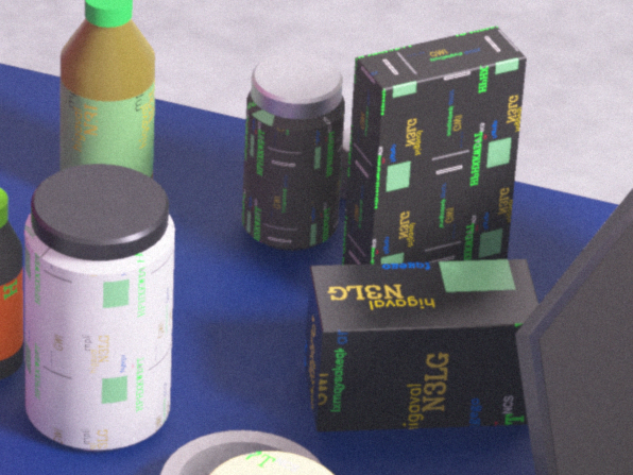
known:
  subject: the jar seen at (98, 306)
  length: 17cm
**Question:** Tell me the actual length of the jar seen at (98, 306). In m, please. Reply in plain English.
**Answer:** The true length of the jar seen at (98, 306), not its pixel size, is 0.17 meters.

